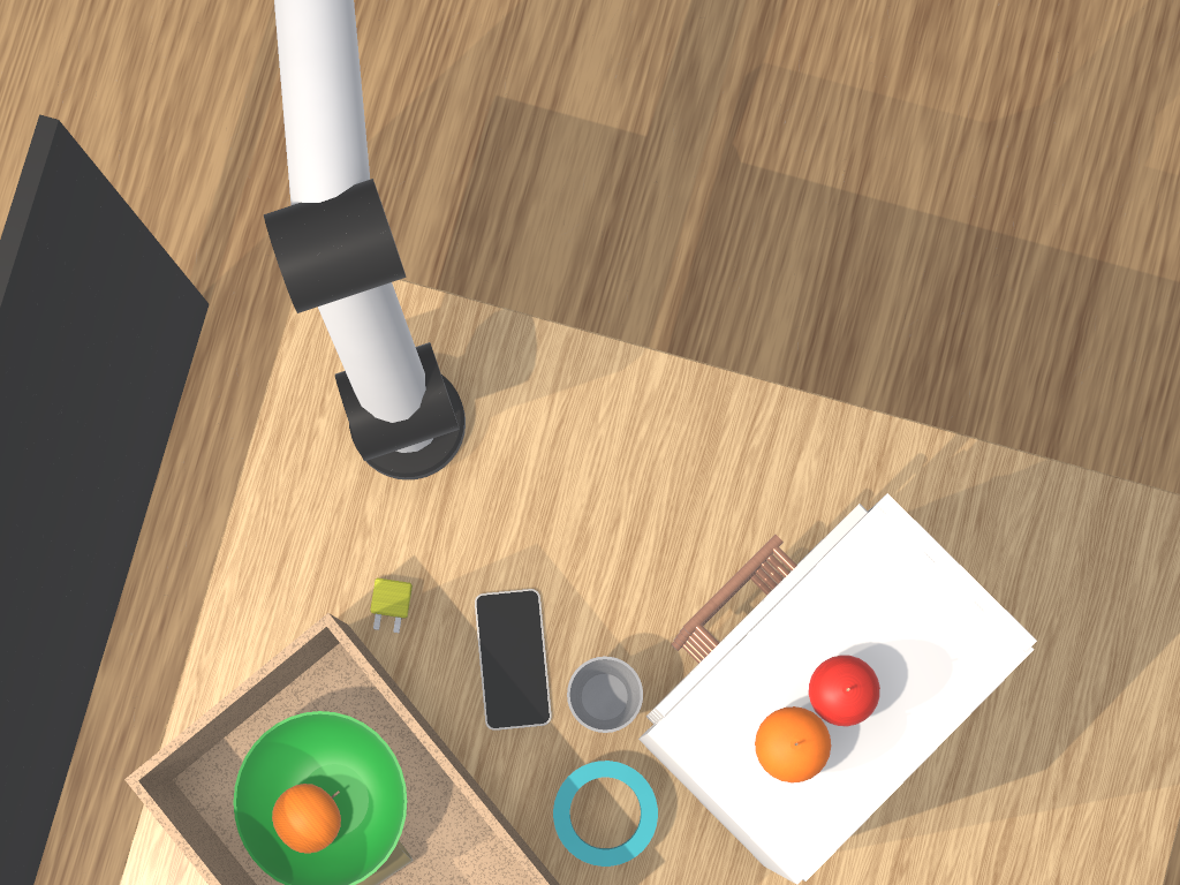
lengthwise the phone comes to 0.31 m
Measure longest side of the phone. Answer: 0.31 m
